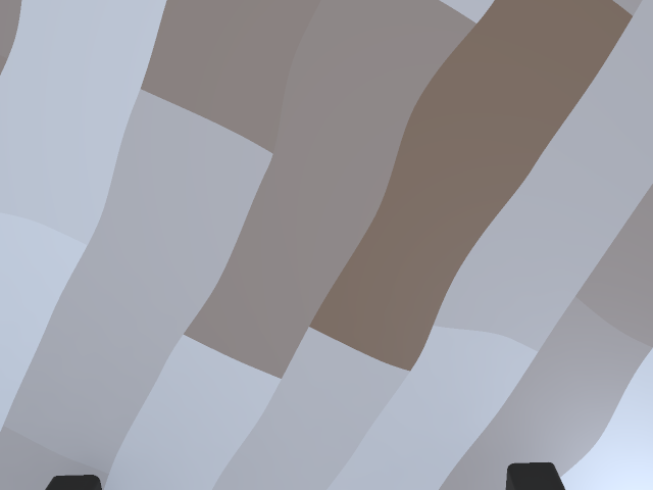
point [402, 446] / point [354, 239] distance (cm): 4.1
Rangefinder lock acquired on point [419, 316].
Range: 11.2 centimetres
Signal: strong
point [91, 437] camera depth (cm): 12
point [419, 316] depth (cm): 11.2
